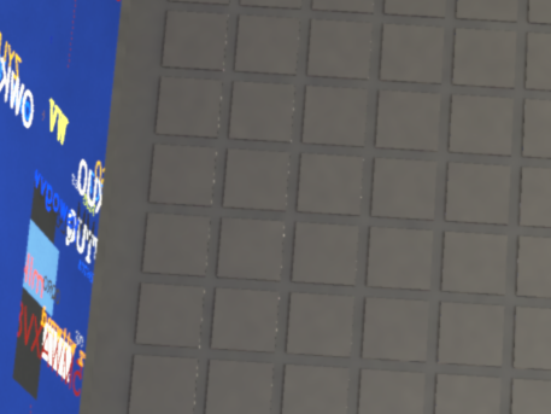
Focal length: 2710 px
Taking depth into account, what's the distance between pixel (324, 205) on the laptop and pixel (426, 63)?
5 centimetres.

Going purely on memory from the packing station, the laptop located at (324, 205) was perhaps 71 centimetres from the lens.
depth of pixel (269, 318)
68 centimetres.

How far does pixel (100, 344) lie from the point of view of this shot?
68 centimetres.

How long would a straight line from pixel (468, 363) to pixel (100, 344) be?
9 centimetres.

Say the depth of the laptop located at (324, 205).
69 centimetres.

